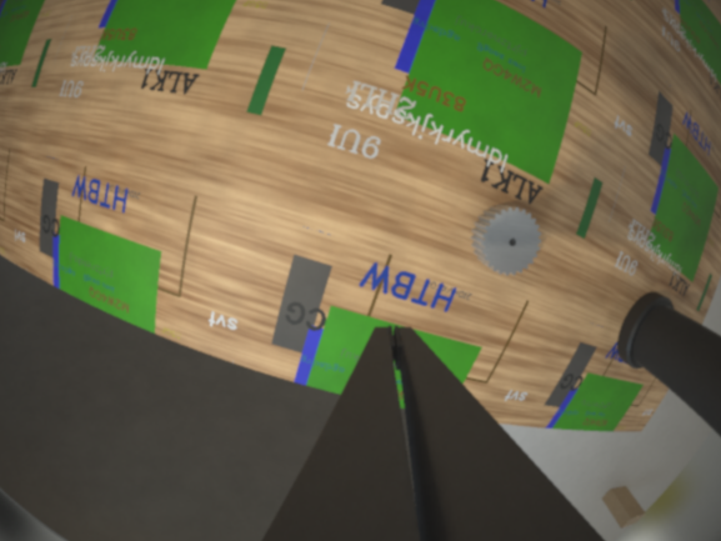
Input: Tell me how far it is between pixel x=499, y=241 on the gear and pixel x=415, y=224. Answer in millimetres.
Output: 63 mm
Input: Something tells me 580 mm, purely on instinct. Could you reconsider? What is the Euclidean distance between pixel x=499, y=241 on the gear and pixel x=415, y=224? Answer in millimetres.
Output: 63 mm
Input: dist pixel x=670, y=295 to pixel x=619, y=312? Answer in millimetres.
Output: 100 mm
